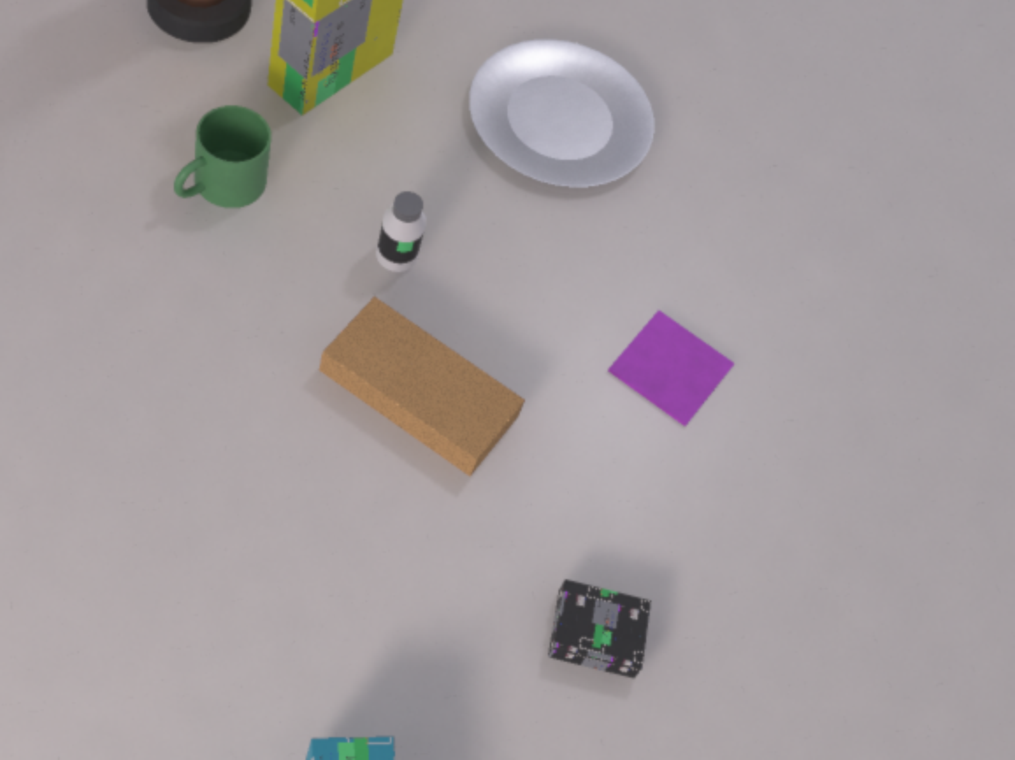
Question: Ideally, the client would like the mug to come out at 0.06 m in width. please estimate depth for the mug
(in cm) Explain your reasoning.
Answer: Actual span ≈ 7.5 cm
Edges: (195, 148), (267, 165)
Span in pixels = √((267 − 195)² + (165 − 148)²) = 74 px
Focal length ≈ 1570 px
Depth = focal length × actual span / span in pixels = 1570 × 7.5 / 74 = 159.1 cm
